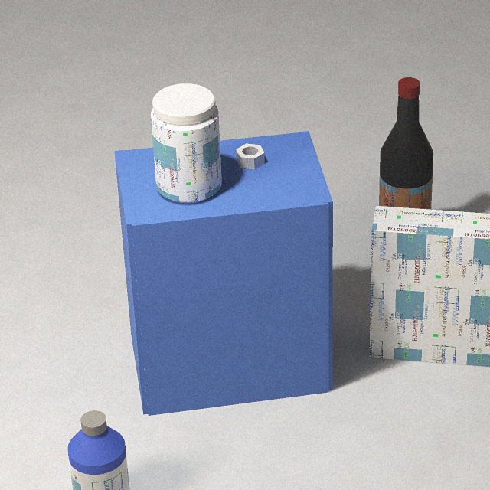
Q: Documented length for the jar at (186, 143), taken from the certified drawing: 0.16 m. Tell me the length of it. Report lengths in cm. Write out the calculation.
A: Actual size = 16.0 cm (from the question)
There's nothing to calculate: the length is 16.0 cm.
